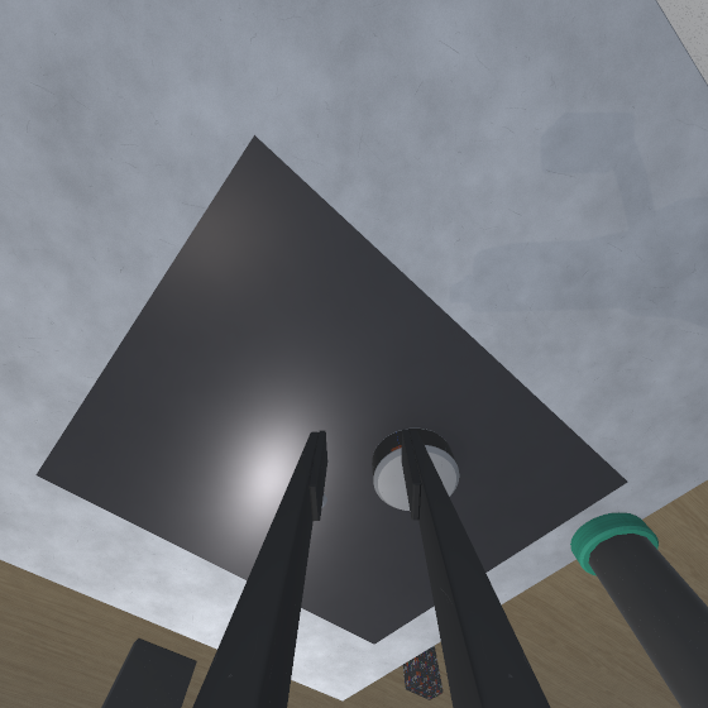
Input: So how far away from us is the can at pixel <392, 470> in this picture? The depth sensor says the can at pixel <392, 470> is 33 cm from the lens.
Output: It's 33 cm.
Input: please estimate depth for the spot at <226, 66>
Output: 23.2 cm.
